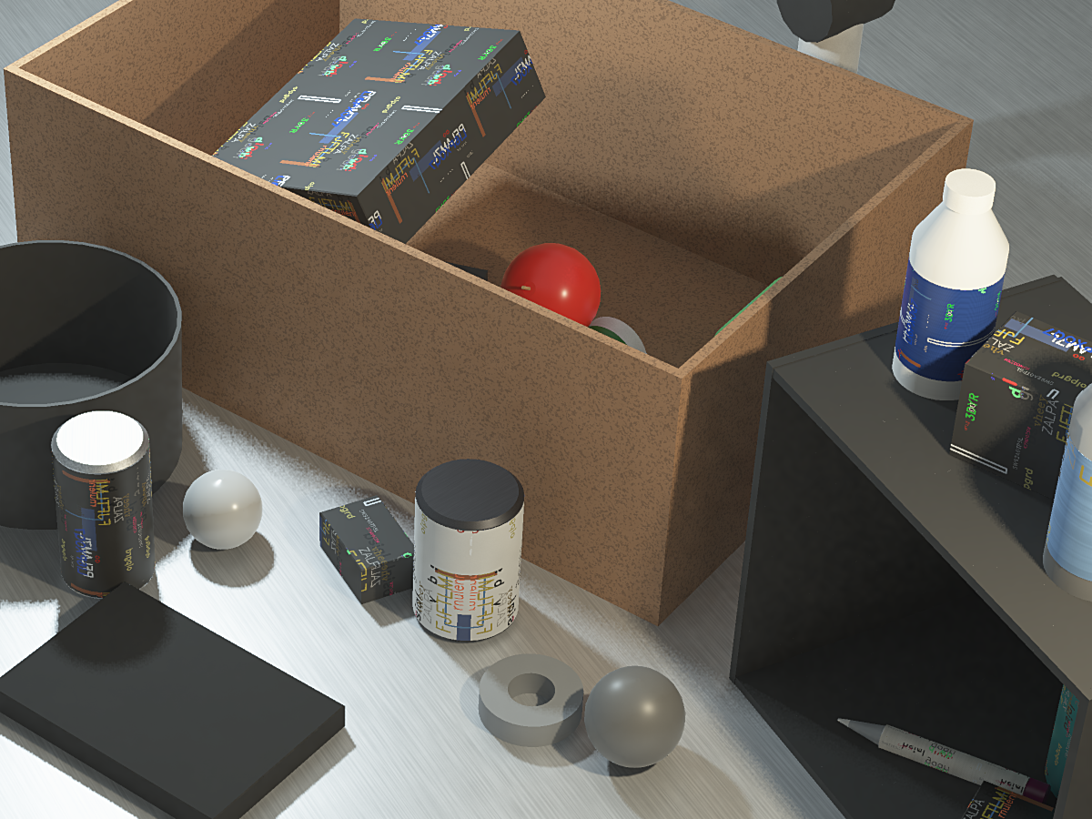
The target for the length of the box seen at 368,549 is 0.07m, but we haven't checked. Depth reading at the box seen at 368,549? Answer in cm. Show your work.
Physical size ≈ 7.7 cm
Opposite edges: (339, 506), (399, 592)
Size in the image = √((399 − 339)² + (592 − 506)²) = 105 px
Focal length ≈ 2890 px
Distance from the camera = focal length × physical size / size in the image = 2890 × 7.7 / 105 = 211.9 cm
